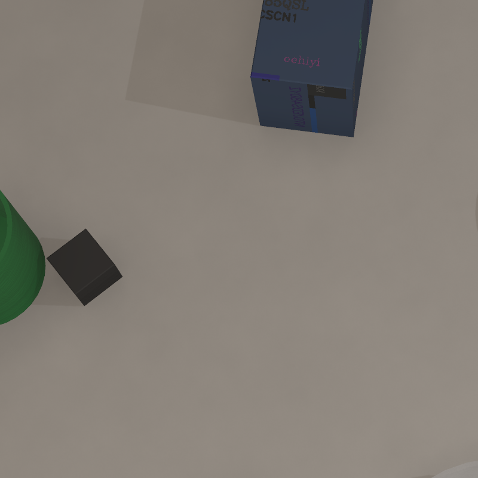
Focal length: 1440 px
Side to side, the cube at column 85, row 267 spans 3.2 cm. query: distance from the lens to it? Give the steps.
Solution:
Physical span ≈ 3.2 cm (given)
Opposite edges: (65, 282), (104, 251)
Apparent span = √((104 - 65)² + (282 - 251)²) = 50 px
Depth = focal length × physical span / apparent span = 1440 × 3.2 / 50 = 92.2 cm
